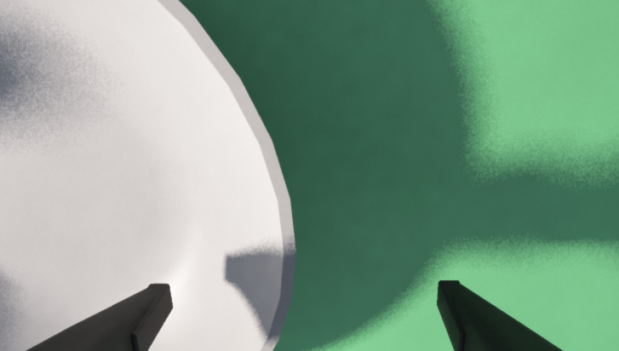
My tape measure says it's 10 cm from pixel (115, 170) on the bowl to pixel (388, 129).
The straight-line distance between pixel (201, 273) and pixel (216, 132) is 6.1 cm.
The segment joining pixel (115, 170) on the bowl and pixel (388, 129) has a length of 10 cm.
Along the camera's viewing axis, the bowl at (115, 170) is 15.4 cm out.
